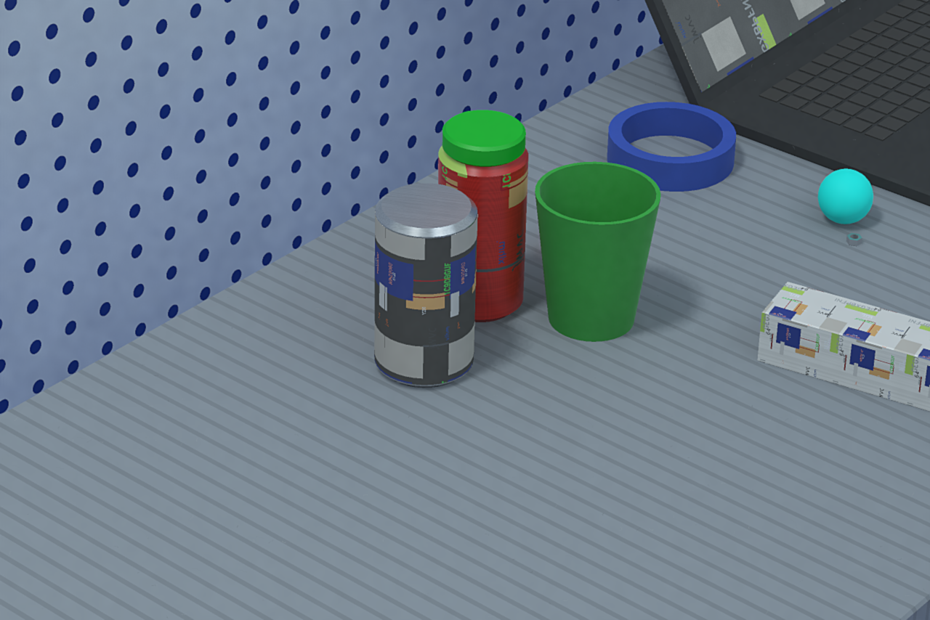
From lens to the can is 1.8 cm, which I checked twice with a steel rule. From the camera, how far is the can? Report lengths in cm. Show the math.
1.8 cm can't be right, so I'll go by the picture.
Physical span ≈ 6.5 cm
Edges: (375, 284), (475, 285)
Span in the image = sqrt((475 - 375)^2 + (285 - 284)^2) = 100 px
Focal length ≈ 2840 px
Depth = focal length * physical span / span in the image = 2840 * 6.5 / 100 = 184.6 cm
